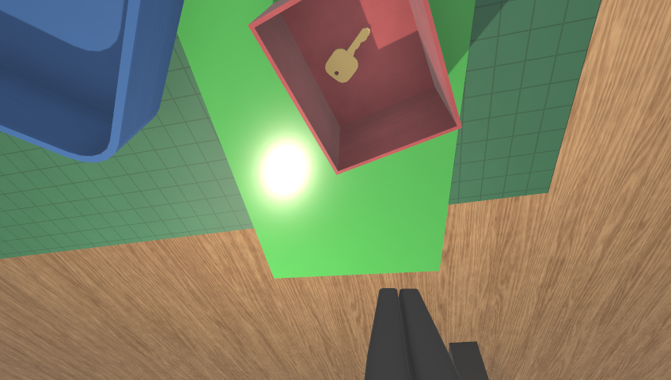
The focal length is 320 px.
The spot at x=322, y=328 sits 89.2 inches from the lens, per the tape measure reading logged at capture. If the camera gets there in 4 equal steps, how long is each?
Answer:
22.3 inches.
